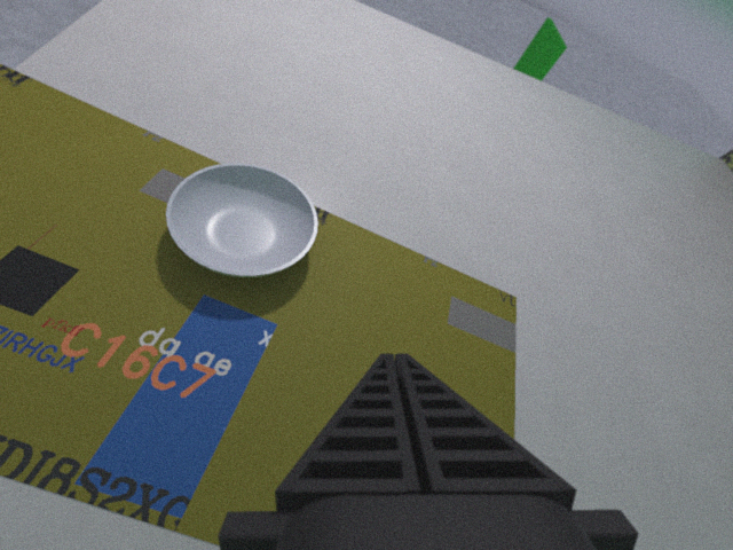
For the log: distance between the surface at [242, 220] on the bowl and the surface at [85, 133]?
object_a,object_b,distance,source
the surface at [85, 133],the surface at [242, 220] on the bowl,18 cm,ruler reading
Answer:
From what you told me, 18 cm.
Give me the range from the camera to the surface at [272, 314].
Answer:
The camera is 29.4 cm from the surface at [272, 314].
